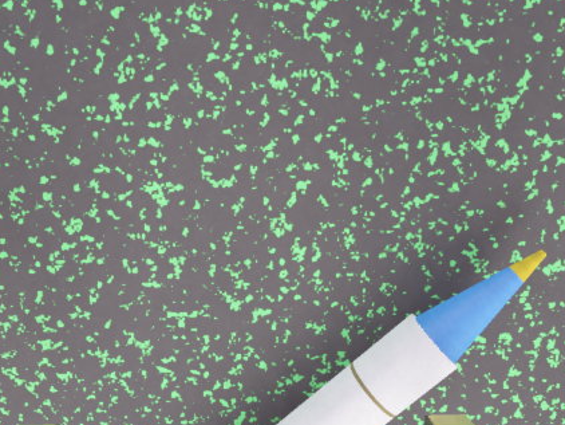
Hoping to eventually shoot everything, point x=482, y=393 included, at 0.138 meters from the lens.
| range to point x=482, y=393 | 0.136 meters |
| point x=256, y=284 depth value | 0.129 meters |
